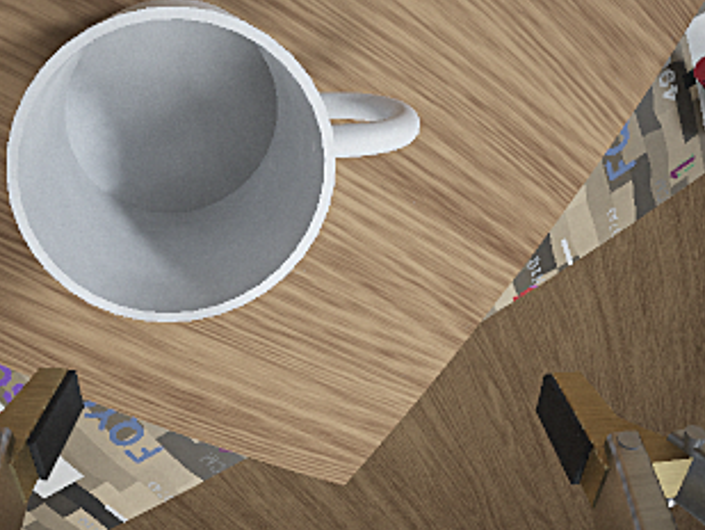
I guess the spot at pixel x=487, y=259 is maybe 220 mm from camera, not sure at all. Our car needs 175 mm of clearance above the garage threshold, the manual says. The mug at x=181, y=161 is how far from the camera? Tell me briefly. 225 mm, roughly.
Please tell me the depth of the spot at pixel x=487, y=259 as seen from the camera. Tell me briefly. Looks like 293 mm.
